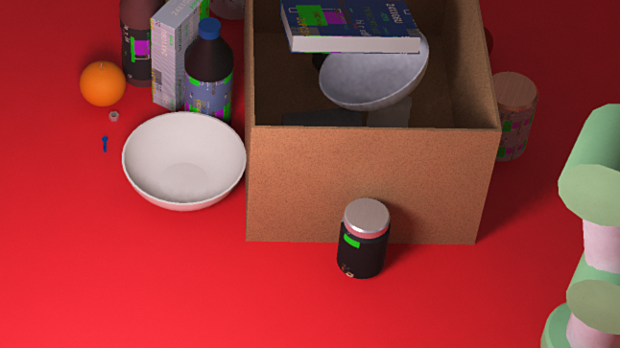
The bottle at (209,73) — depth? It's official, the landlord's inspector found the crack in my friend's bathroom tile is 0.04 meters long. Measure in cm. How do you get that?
True size ≈ 6.5 cm
Endpoints: (185, 70), (233, 72)
Size in the image = √((233 − 185)² + (72 − 70)²) = 48 px
Focal length ≈ 1390 px
Depth = focal length × true size ÷ size in the image = 1390 × 6.5 ÷ 48 = 188.2 cm
